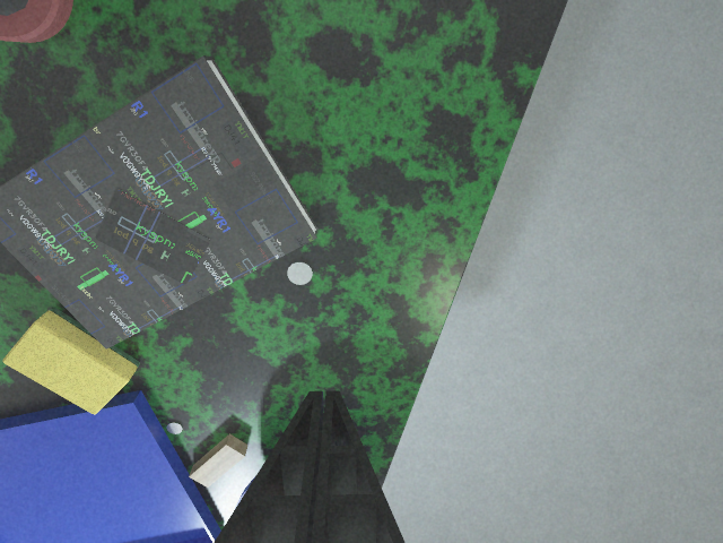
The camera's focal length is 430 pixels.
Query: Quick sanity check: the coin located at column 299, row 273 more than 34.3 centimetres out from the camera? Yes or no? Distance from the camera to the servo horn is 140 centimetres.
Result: Yes.
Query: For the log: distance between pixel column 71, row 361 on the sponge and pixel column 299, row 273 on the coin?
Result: 24.4 centimetres.
